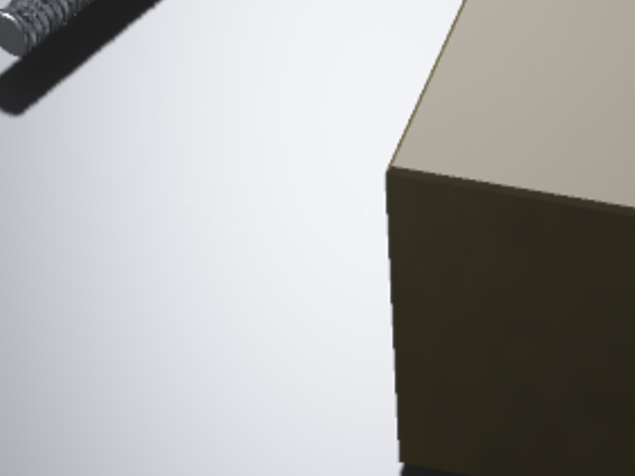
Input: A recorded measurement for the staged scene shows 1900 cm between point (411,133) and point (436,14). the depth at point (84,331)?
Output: Around 42 cm
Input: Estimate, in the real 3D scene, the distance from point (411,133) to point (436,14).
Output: 1900 cm can't be right. It looks like about 7.9 cm.
